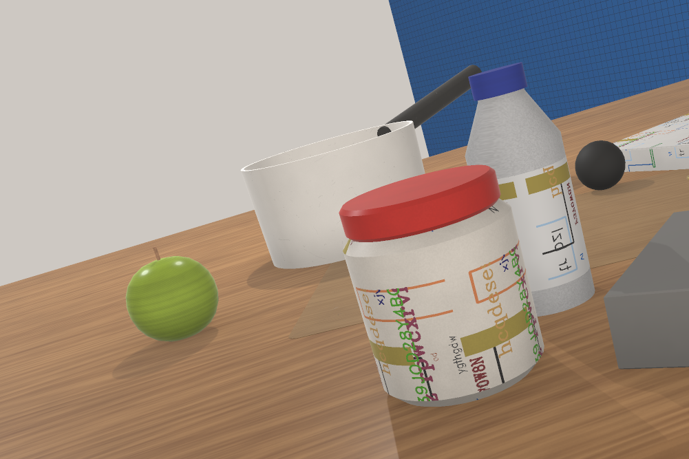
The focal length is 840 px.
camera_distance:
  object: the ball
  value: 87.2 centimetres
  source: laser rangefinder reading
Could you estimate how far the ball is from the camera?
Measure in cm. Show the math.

Depth: about 87.2 cm (your figure)
So the depth is 87.2 cm.
